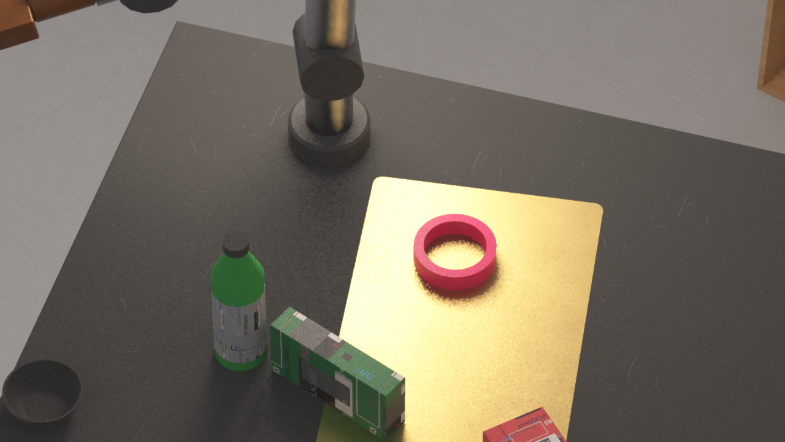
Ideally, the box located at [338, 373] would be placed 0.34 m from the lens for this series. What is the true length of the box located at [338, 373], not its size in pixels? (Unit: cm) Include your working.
Depth ≈ 387.3 cm
Opposite edges: (269, 330), (404, 414)
Apparent span = √((404 − 269)² + (414 − 330)²) = 159 px
Focal length ≈ 3370 px
True span = depth × apparent span / focal length = 387.3 × 159 / 3370 = 18.3 cm
